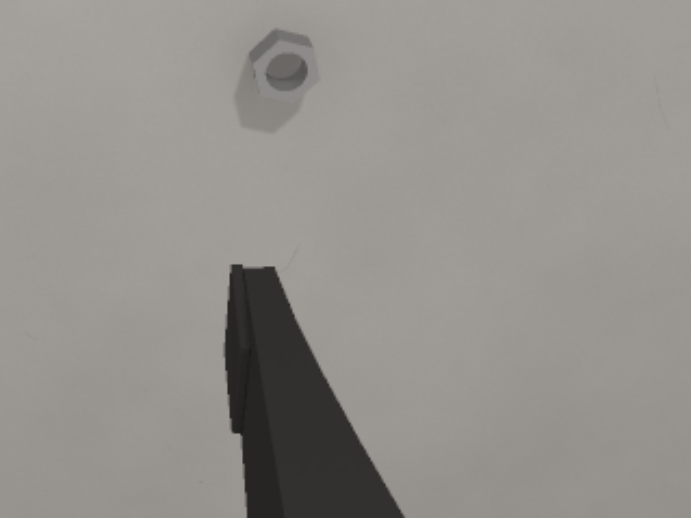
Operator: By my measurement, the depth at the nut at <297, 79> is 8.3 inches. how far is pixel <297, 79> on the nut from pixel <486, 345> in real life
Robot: approximately 3.7 inches
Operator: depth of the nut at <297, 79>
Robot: 8.3 inches
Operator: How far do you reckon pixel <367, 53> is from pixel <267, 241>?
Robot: approximately 2 inches
